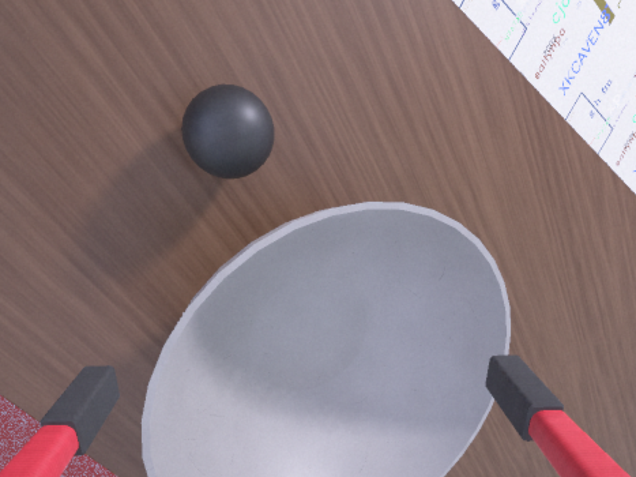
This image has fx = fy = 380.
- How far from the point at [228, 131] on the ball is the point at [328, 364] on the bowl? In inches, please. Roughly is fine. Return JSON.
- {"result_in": 6}
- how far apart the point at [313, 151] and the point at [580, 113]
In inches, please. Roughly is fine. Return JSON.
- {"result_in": 8}
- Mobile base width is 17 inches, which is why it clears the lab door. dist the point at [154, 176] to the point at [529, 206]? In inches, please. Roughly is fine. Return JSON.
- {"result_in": 10}
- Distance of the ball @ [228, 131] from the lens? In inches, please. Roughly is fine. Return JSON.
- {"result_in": 6}
